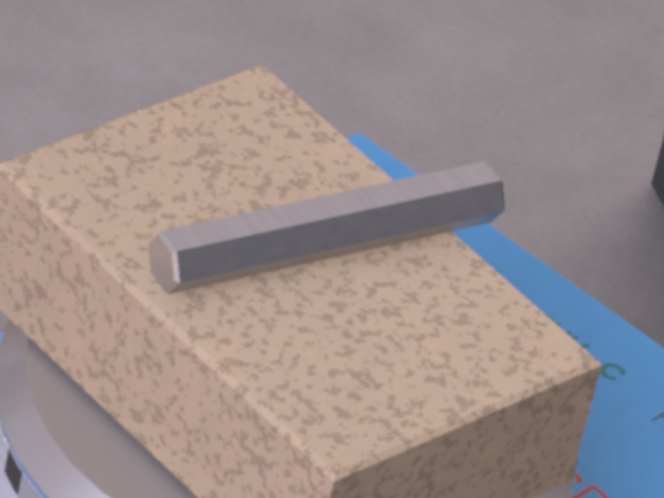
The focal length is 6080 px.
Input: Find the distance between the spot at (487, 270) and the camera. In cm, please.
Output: 86 centimetres
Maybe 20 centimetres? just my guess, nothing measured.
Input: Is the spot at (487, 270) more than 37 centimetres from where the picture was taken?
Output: Yep
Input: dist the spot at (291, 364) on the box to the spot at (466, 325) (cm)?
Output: 3 centimetres
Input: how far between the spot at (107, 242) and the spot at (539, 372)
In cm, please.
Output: 6 centimetres
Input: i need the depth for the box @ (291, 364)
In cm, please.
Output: 84 centimetres
